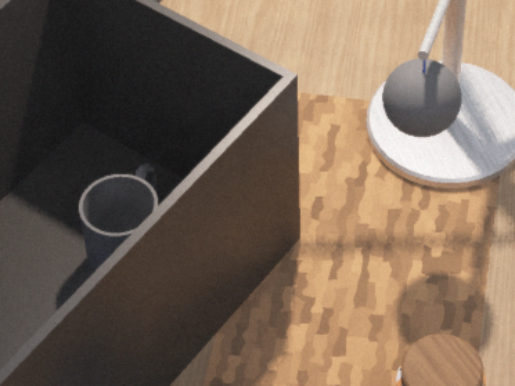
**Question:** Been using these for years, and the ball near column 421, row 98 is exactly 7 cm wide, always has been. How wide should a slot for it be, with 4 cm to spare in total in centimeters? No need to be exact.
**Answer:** 11 cm.

